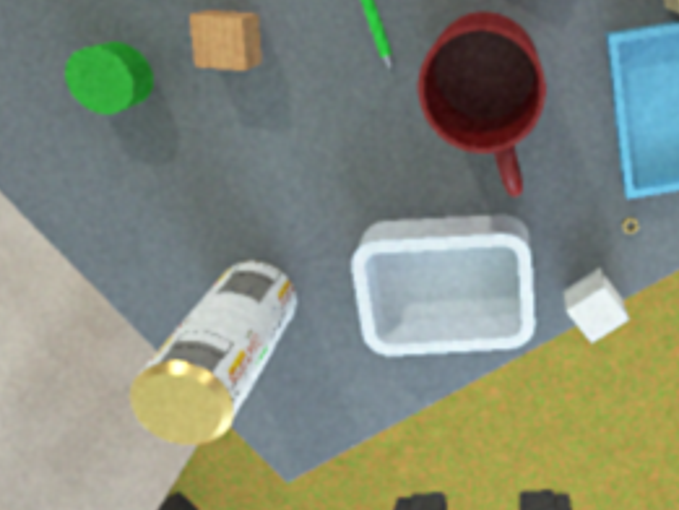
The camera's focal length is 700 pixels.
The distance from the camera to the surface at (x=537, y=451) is 1627 millimetres.
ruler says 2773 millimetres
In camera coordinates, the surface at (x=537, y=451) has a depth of 2773 millimetres.
